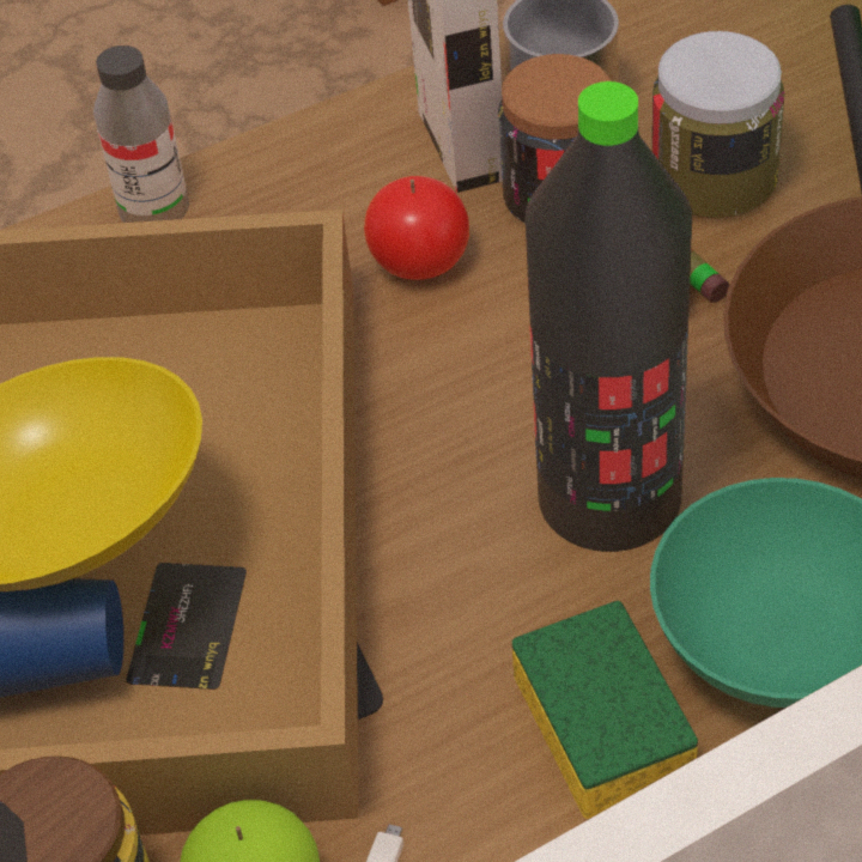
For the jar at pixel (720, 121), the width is 85 mm.
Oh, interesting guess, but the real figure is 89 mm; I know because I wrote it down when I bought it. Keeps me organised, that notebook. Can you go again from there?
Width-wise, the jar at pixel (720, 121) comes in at 89 mm.
